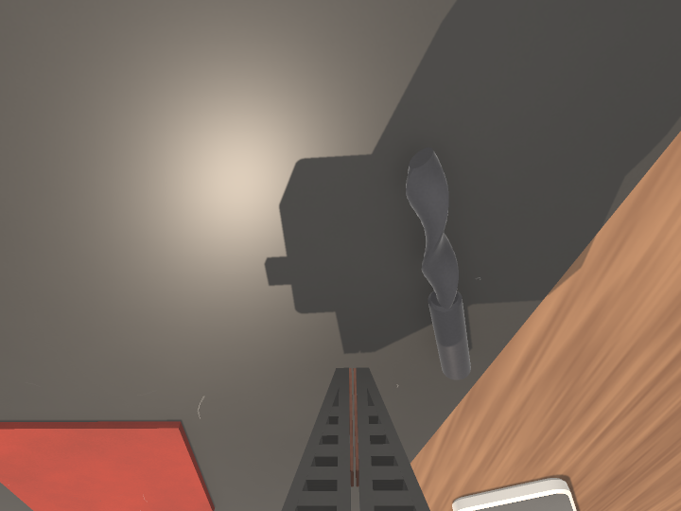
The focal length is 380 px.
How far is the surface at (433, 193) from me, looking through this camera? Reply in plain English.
Approximately 9.4 centimetres.
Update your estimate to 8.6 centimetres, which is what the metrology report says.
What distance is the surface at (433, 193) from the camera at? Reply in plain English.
From what you told me, 8.6 centimetres.
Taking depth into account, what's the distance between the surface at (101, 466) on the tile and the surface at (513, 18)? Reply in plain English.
22.3 centimetres
